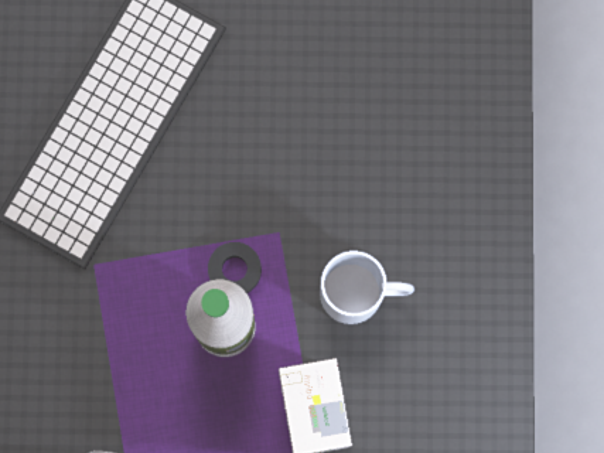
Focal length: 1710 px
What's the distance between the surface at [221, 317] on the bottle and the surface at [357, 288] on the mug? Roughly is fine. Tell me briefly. approx 0.3 metres
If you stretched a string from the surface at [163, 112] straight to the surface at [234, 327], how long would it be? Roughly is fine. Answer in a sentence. That's roughly 0.4 metres.
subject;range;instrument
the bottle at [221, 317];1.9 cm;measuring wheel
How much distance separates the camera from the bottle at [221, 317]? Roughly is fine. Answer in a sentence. That 1.9 cm doesn't fit this picture. I'd estimate 1.9 metres.
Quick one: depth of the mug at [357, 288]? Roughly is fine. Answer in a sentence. The camera is 2.2 metres from the mug at [357, 288].
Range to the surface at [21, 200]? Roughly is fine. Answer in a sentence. I'd estimate 2.2 metres.
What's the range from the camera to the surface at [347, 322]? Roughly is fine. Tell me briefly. Maybe 2.1 metres.
